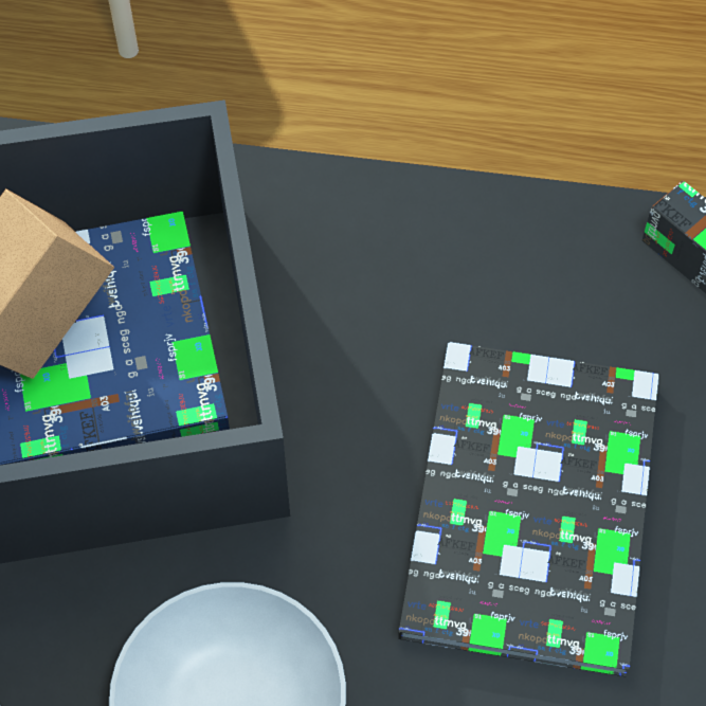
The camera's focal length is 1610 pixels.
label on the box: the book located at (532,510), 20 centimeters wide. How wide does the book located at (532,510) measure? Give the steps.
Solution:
Physical size ≈ 20.0 cm (given)
There's nothing to calculate: the width is 20.0 cm.
